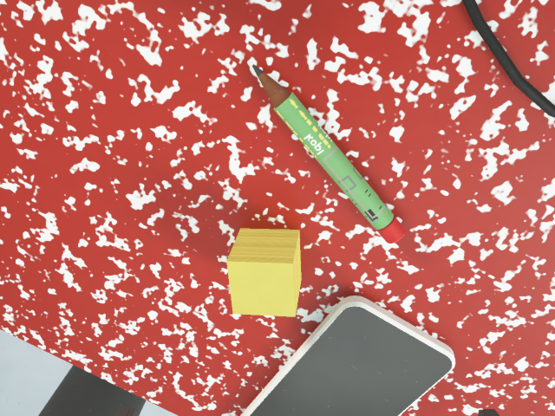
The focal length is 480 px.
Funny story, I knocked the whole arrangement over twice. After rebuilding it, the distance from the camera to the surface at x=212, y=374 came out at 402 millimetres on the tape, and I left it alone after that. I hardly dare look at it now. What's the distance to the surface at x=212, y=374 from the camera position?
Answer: 402 millimetres
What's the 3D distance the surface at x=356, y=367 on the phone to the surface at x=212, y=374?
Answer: 123 millimetres
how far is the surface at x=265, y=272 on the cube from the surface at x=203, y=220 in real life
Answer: 66 millimetres
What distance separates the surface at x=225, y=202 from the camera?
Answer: 324 millimetres
